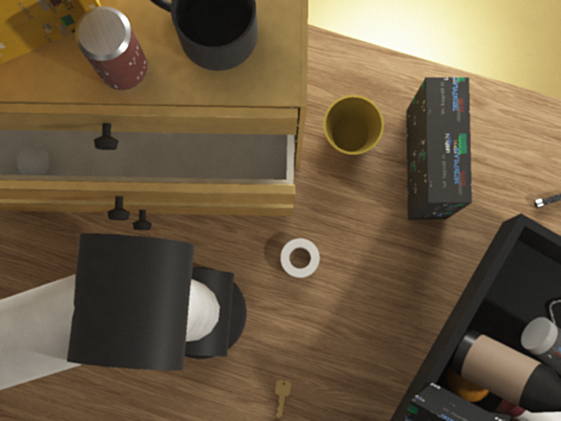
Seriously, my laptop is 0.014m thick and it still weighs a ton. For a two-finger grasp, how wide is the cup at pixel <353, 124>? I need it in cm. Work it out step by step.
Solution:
Distance from the camera ≈ 149.7 cm
Endpoints: (323, 124), (383, 124)
Apparent size = 383 - 323 = 60 px
Focal length ≈ 1050 px
Real size = distance from the camera · apparent size / focal length = 149.7 · 60 / 1050 = 8.6 cm
